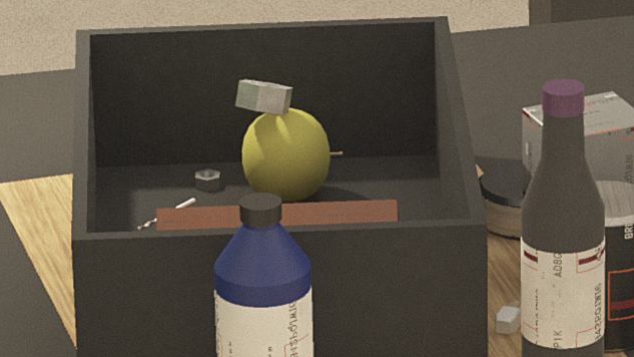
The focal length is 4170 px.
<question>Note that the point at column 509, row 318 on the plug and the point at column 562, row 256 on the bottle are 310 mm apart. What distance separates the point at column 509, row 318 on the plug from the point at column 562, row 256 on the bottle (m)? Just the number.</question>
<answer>0.31</answer>
